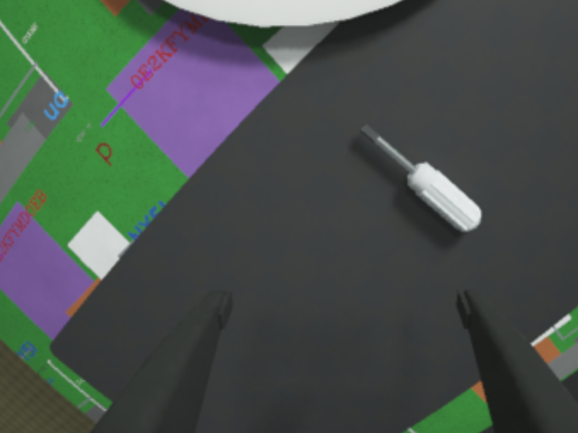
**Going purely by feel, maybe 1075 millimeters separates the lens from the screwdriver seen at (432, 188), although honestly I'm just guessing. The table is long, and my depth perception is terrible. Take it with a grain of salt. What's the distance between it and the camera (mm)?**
268 millimeters

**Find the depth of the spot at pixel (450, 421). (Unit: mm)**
362 millimeters

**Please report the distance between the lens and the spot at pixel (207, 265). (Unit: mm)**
322 millimeters

